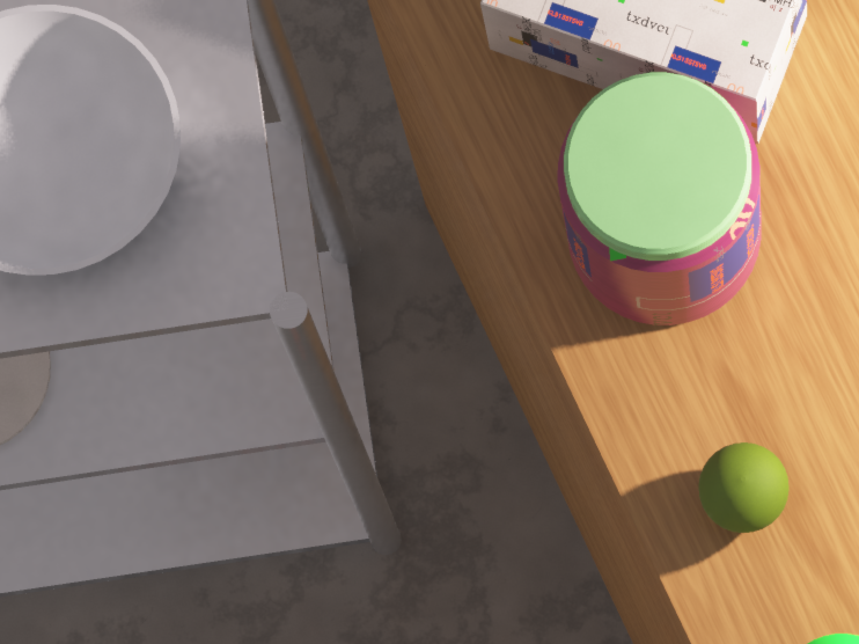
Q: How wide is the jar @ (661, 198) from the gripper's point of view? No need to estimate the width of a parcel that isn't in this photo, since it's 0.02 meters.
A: approx. 0.09 meters
